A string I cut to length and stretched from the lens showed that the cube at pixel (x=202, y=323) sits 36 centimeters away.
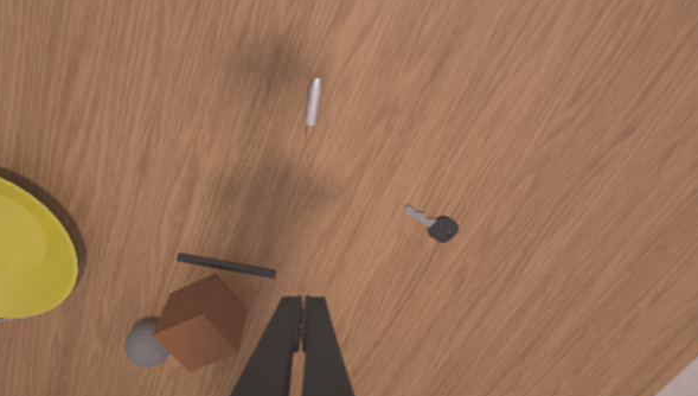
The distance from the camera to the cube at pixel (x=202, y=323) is 36 centimeters.
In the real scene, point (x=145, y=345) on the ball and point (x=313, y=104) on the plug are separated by 24 centimeters, point to point.
